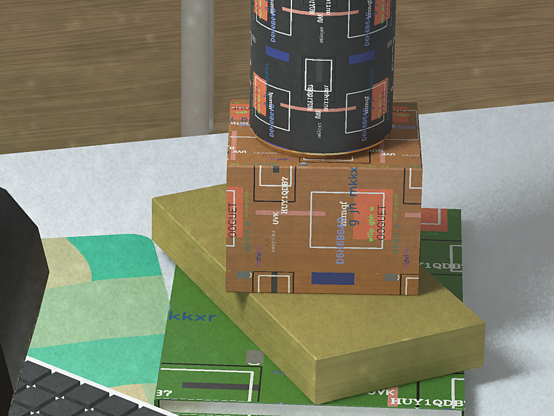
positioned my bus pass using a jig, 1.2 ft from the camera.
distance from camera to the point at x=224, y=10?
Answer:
12.9 ft.
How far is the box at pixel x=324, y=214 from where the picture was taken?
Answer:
5.3 ft.
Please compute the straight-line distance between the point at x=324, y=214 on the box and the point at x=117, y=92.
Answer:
6.9 ft.
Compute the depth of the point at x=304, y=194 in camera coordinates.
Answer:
5.3 ft.
